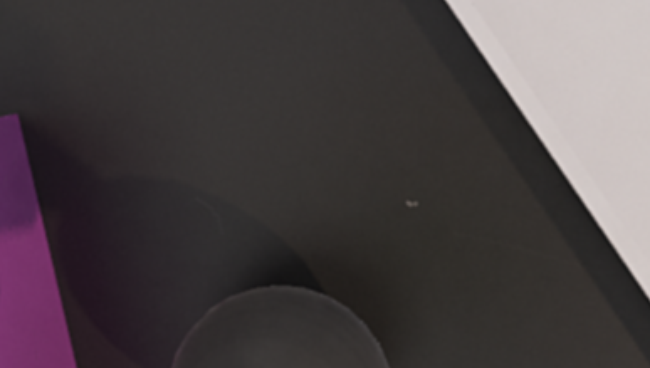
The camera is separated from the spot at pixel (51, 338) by 0.2 metres.
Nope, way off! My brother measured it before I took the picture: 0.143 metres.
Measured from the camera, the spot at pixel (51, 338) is 0.143 metres away.
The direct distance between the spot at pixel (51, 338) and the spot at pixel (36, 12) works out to 0.05 metres.
